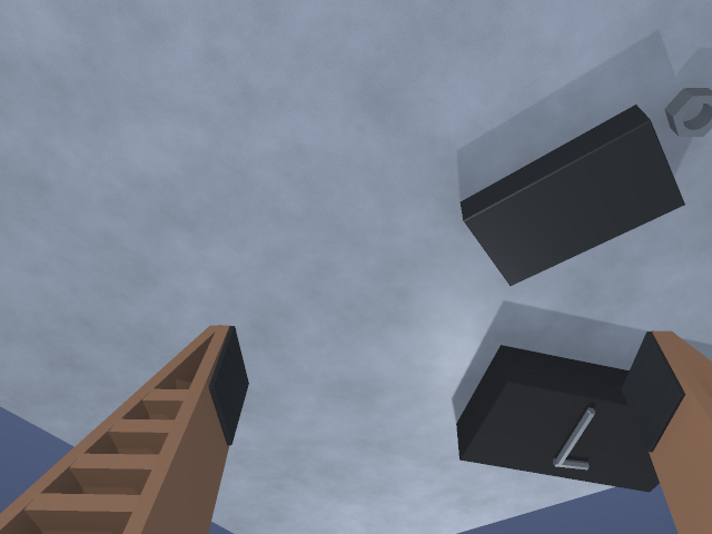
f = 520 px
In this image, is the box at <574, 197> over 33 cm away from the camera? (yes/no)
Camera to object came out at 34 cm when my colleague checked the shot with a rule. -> Yes.
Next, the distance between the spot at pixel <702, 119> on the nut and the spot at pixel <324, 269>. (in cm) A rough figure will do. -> 29 cm.
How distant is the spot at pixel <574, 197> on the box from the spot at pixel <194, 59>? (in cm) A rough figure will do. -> 26 cm.
